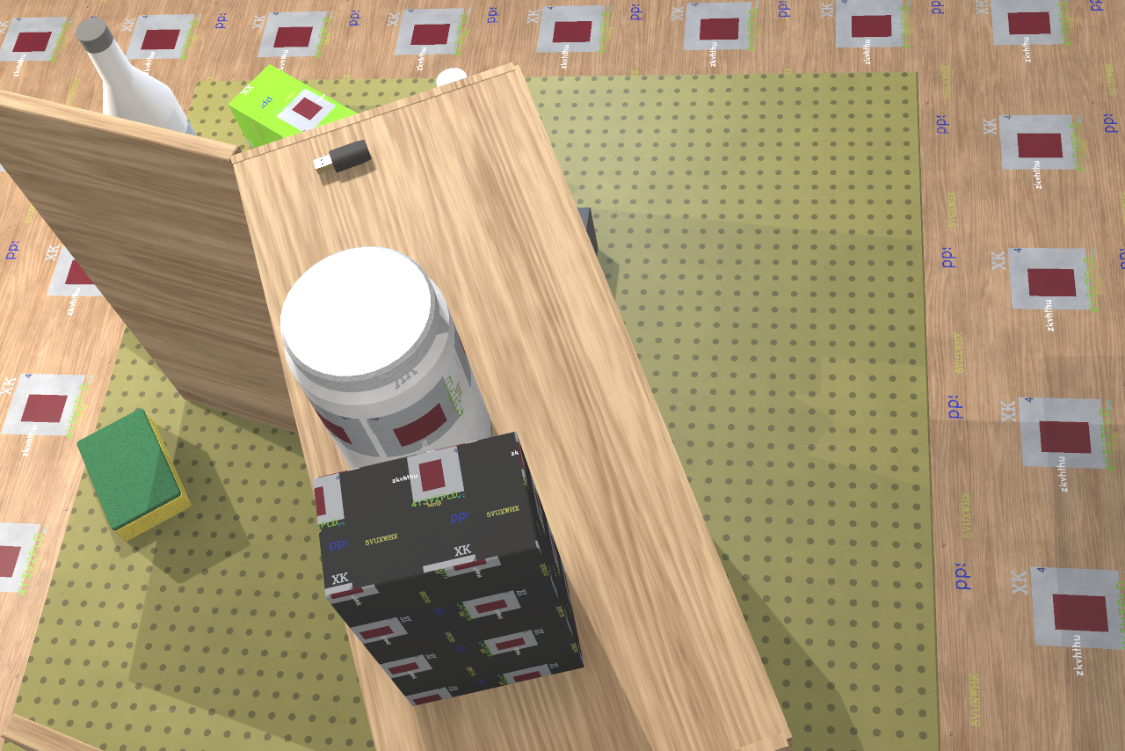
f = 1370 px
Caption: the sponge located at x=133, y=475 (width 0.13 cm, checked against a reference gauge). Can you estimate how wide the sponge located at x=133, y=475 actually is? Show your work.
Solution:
0.13 cm can't be right, so I'll go by the picture.
Distance from the camera: about 136.6 cm
Edges: (96, 491), (170, 458)
Apparent size = sqrt((170 - 96)^2 + (491 - 458)^2) = 81 px
Actual size = distance from the camera * apparent size / focal length = 136.6 * 81 / 1370 = 8.1 cm
